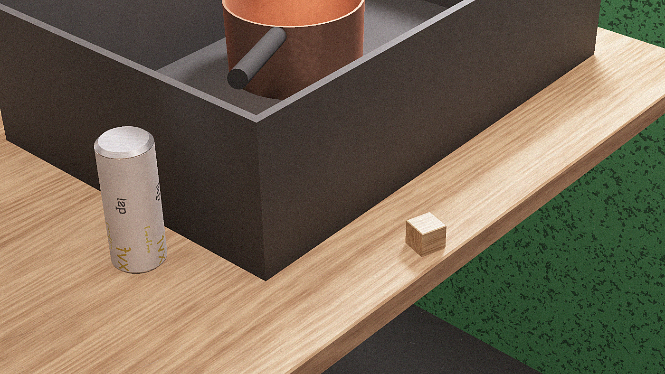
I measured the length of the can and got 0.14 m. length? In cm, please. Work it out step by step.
Physical size = 14.0 cm (as stated)
So the length is 14.0 cm.
